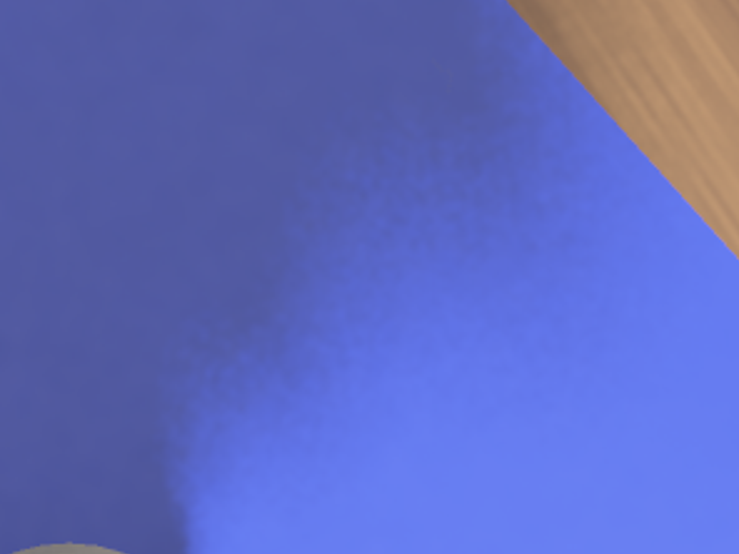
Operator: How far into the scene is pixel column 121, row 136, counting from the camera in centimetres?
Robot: 18cm
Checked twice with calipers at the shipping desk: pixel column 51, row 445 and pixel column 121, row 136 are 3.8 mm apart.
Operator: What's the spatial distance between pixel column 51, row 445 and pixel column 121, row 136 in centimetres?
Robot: About 3.8cm, going by the photo. Is 3.8 mm a typo?
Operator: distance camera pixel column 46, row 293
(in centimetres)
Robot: 17.2cm
